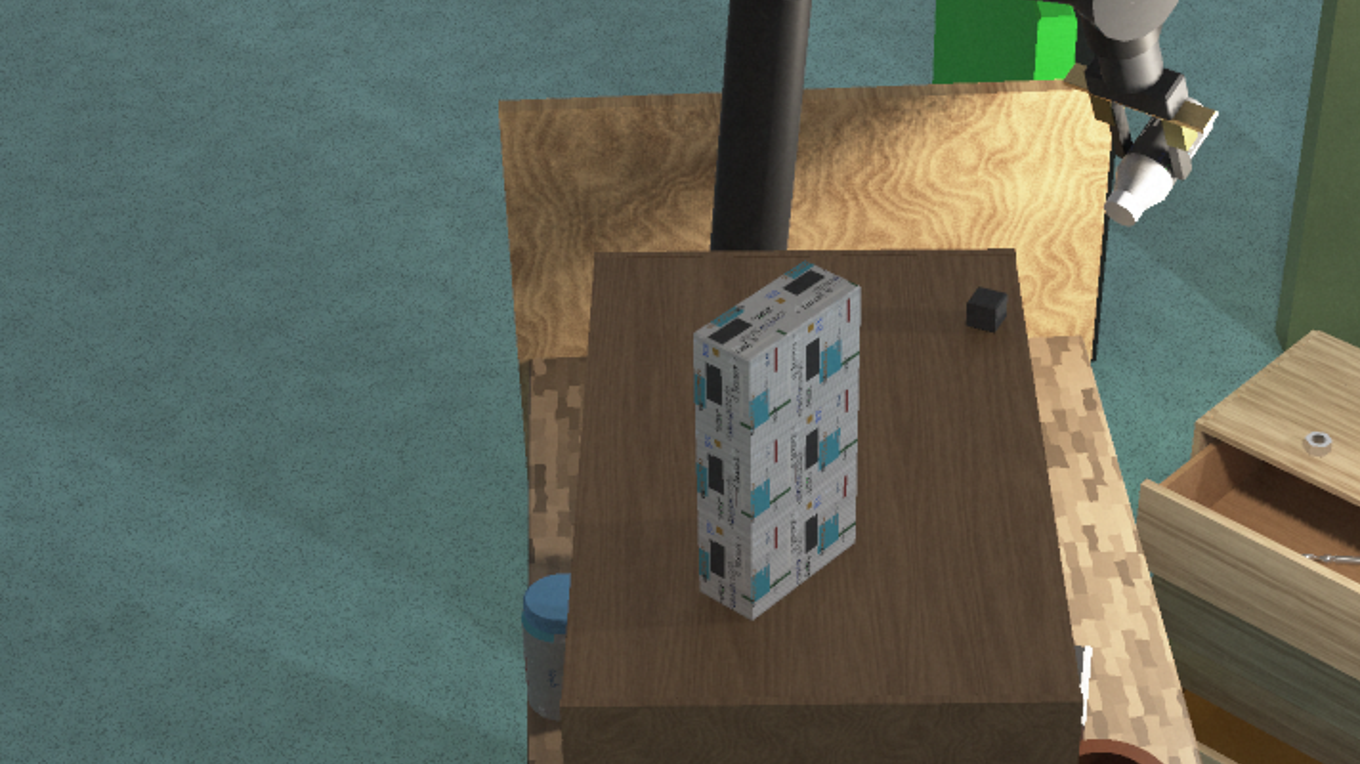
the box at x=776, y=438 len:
18cm.
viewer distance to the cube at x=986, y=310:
156cm.
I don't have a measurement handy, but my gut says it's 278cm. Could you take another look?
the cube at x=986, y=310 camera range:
156cm.
